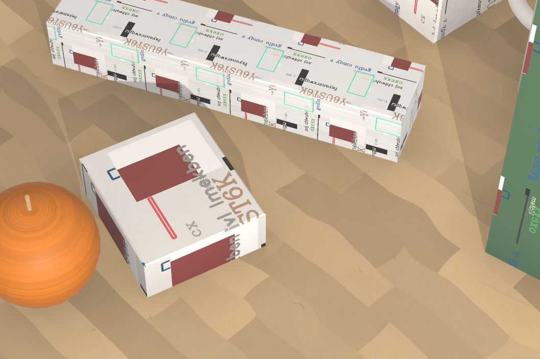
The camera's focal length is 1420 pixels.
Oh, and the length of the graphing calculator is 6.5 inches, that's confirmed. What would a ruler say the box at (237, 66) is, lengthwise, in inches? 8.8 inches
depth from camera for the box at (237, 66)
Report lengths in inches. 32.1 inches
